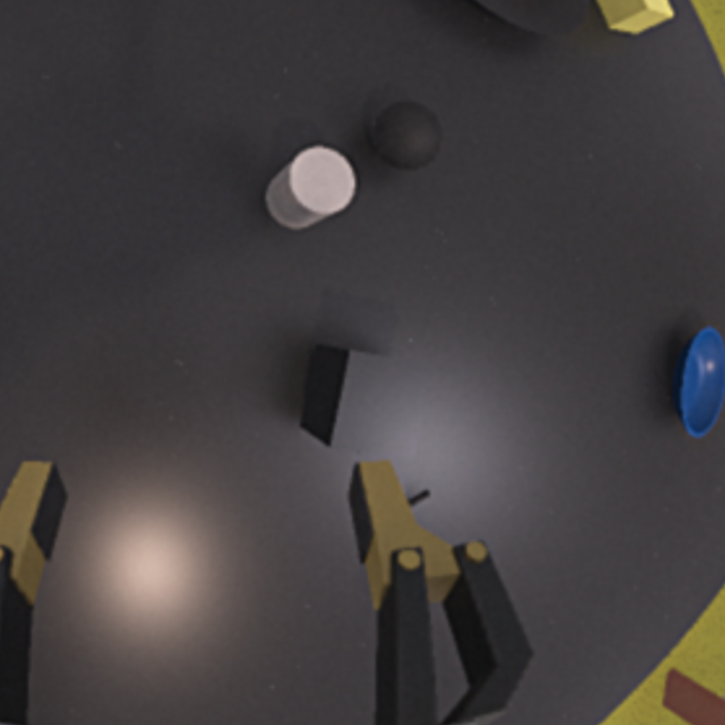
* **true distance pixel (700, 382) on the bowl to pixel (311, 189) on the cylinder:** 431 millimeters.
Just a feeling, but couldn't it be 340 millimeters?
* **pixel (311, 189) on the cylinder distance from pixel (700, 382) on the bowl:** 431 millimeters.
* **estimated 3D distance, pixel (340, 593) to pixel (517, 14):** 404 millimeters.
